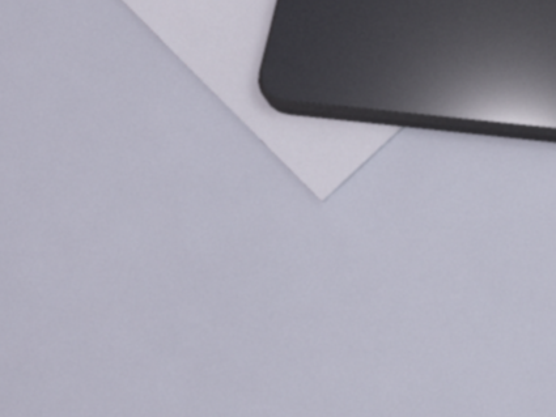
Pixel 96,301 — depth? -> 0.666 m
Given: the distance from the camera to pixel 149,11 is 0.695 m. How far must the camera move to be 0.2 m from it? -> 0.495 m
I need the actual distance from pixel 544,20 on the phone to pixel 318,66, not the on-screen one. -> 0.068 m
